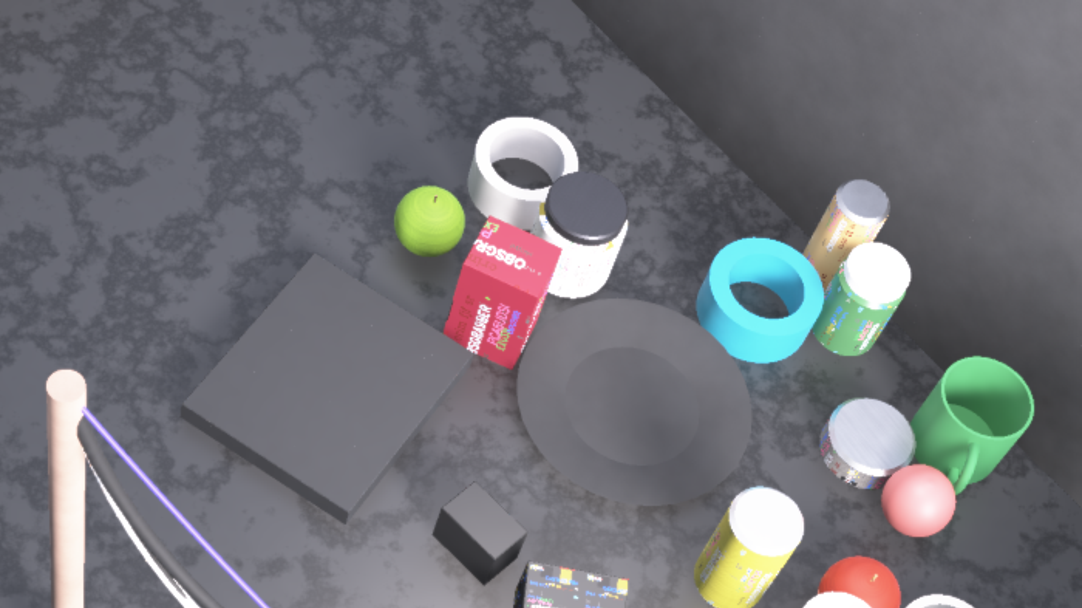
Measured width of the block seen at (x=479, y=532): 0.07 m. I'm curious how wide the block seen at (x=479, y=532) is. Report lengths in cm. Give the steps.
Real size ~ 7.0 cm, as given
There's nothing to calculate: the width is 7.0 cm.
